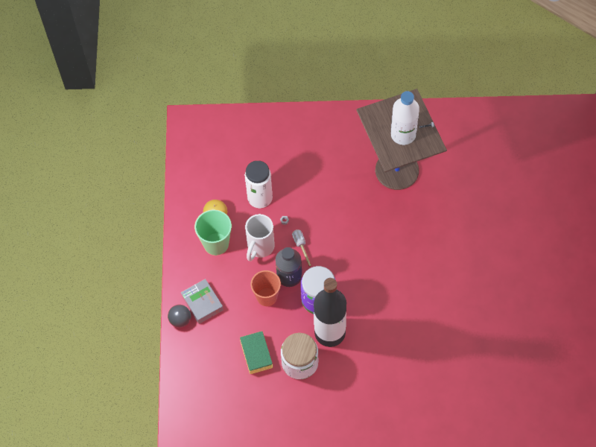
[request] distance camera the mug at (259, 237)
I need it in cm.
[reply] Approx. 330 centimeters
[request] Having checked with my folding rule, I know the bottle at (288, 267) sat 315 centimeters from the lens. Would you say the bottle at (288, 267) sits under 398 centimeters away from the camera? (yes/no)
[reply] Yes
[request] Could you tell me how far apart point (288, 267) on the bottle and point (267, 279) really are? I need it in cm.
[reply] Approx. 8 centimeters
